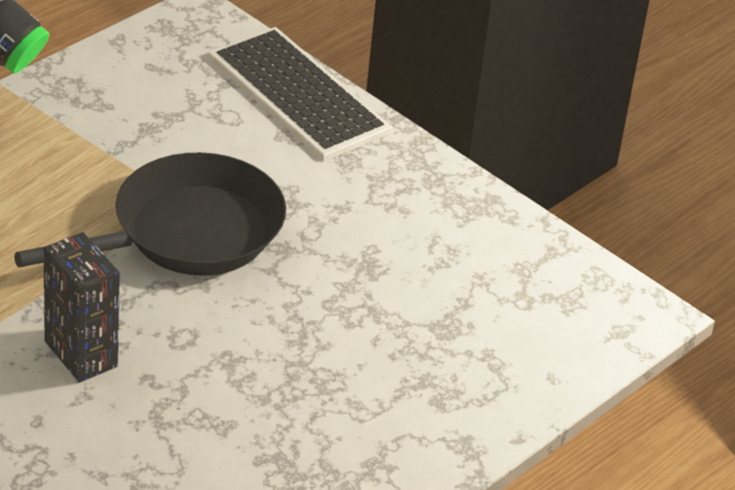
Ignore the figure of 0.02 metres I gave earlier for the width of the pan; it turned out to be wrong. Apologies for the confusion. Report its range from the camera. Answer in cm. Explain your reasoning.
Physical size ≈ 23.1 cm
Opposite edges: (119, 190), (276, 234)
Apparent size = √((276 − 119)² + (234 − 190)²) = 163 px
Focal length ≈ 2240 px
Depth = focal length × physical size / apparent size = 2240 × 23.1 / 163 = 317.4 cm
